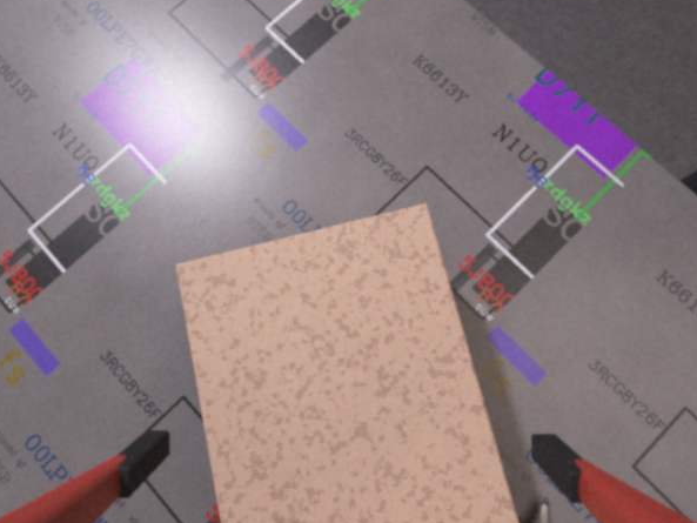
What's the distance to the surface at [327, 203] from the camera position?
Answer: 0.264 metres
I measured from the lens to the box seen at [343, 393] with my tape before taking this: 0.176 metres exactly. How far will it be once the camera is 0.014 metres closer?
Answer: 0.162 metres
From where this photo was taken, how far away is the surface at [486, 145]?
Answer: 0.266 metres
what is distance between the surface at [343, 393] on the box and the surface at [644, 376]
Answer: 0.167 metres
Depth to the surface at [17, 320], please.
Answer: 0.257 metres
